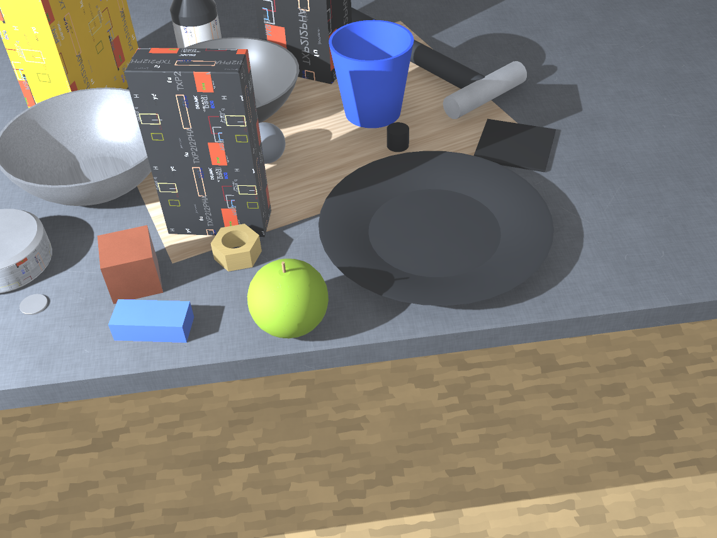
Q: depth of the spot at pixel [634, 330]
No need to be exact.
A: Around 163 centimetres.
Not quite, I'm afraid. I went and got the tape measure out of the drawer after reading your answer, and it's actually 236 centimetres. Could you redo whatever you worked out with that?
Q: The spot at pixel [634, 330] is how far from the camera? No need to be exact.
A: The camera is 236 centimetres from the spot at pixel [634, 330].
